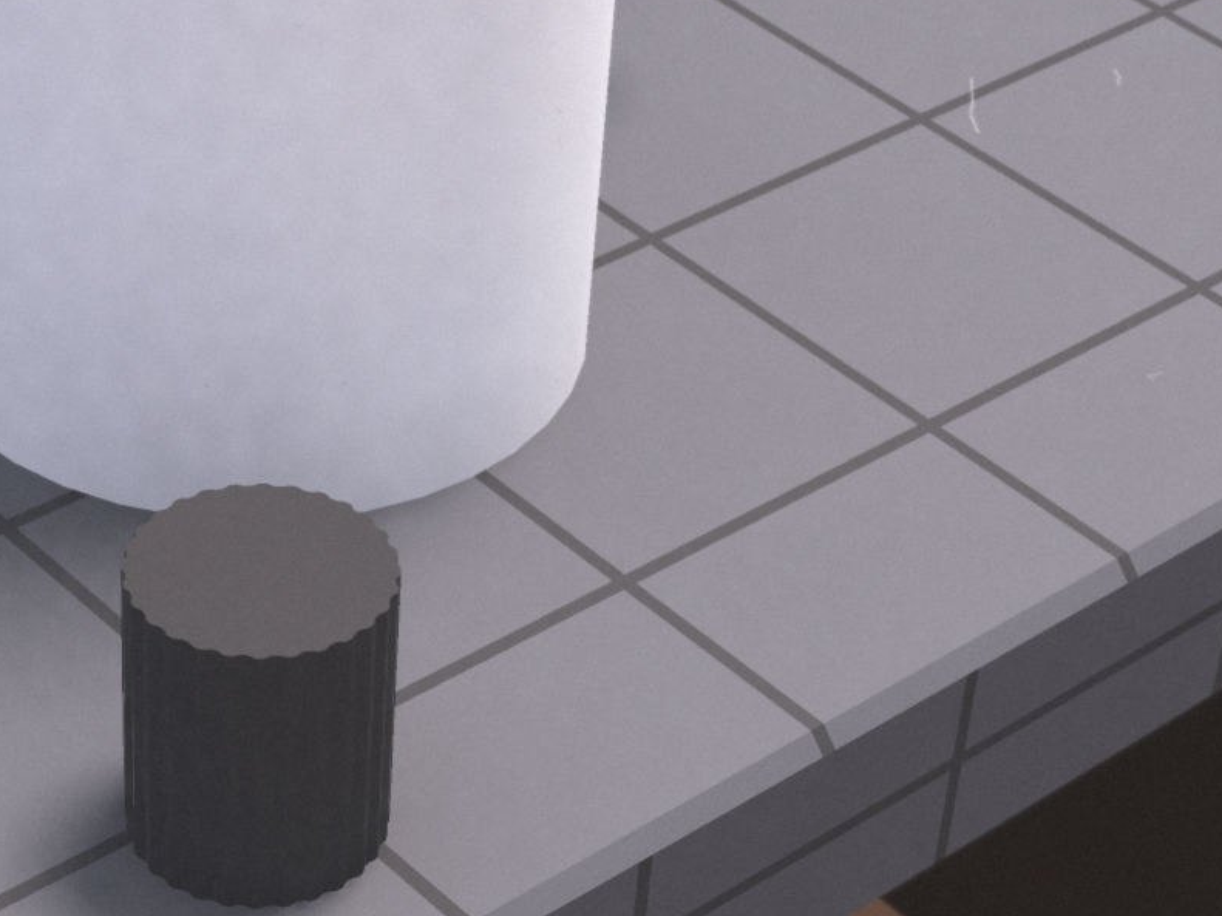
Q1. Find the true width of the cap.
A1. 24mm.

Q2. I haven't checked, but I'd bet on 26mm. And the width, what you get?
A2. 24mm.

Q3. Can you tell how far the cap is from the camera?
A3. 314mm.

